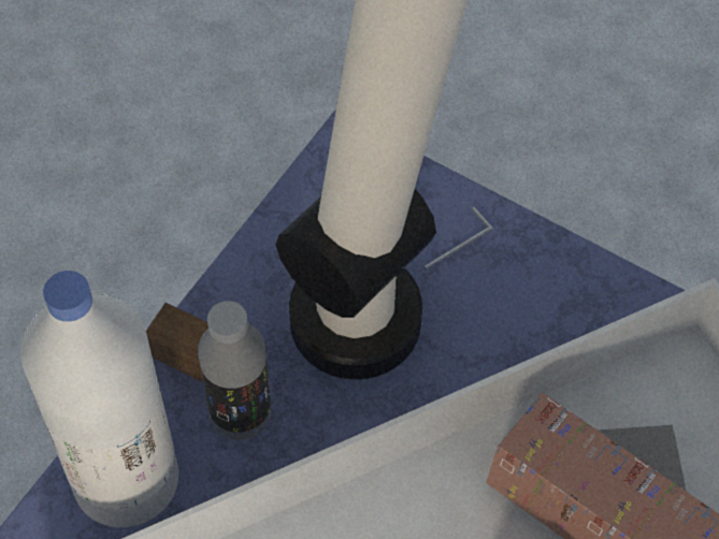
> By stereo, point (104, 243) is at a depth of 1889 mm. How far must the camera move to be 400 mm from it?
1489 mm
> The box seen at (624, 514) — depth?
1007 mm
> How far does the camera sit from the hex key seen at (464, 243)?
1191 mm
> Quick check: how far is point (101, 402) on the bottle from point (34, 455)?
877 mm
